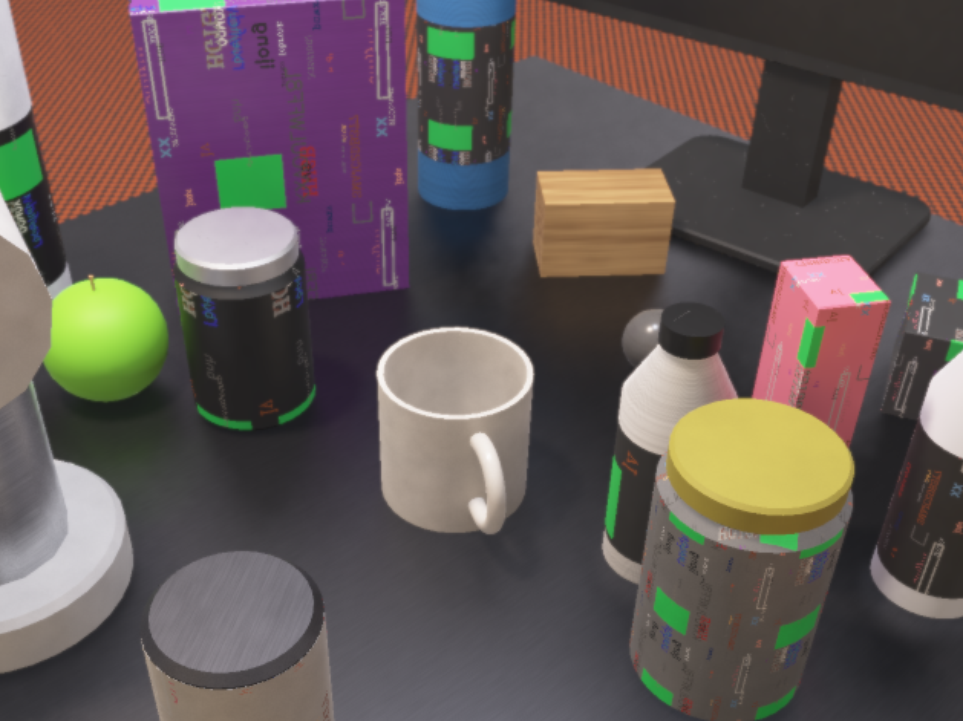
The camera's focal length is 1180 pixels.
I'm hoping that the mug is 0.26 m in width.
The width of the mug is 0.082 m.
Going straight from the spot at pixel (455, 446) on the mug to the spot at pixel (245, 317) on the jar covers 0.151 m.
